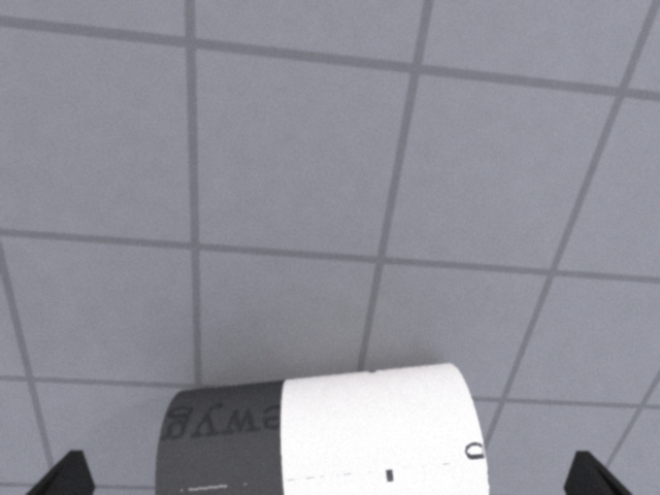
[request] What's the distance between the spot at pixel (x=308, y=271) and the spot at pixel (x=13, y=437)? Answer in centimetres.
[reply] 8.7 centimeters
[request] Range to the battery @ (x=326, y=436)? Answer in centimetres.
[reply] 8.9 centimeters
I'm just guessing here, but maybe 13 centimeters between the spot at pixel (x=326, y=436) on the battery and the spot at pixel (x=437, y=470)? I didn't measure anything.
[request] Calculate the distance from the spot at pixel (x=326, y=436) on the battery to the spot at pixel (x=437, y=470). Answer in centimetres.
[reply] 2.1 centimeters
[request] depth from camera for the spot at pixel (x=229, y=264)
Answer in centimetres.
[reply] 9.8 centimeters
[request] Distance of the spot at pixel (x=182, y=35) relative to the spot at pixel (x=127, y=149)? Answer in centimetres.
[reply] 2.2 centimeters
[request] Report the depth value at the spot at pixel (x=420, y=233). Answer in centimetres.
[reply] 9.7 centimeters
